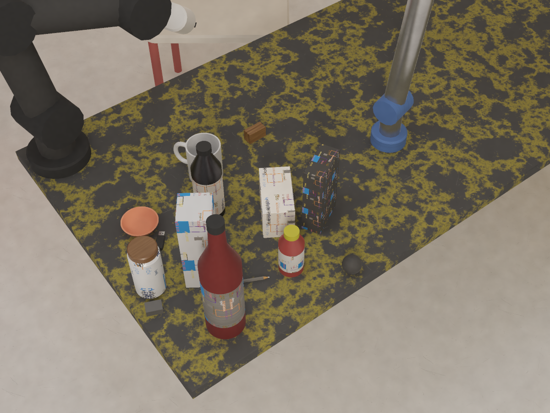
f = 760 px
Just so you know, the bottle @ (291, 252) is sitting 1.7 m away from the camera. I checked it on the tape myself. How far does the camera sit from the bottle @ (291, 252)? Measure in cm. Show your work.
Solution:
Depth ≈ 170.0 cm (from the question)
Answer: 170.0 cm
